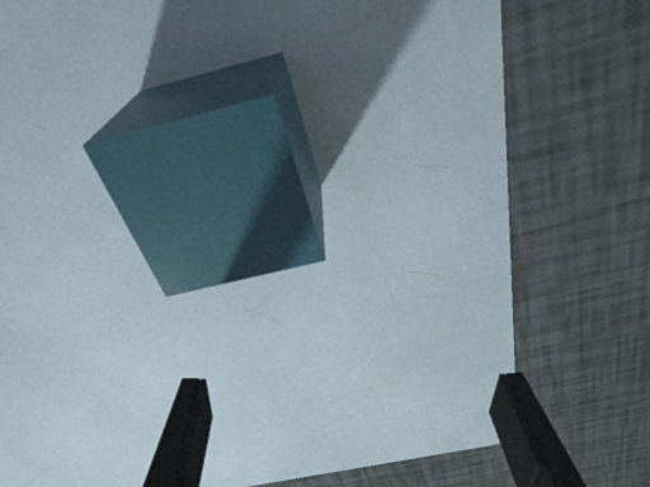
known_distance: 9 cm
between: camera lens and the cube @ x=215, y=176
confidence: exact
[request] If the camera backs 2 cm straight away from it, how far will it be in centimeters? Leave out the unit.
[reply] 11
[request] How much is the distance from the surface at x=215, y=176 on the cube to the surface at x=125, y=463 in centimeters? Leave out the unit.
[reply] 15.4
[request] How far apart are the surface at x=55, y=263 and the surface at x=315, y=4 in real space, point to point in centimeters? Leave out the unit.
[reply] 10.1
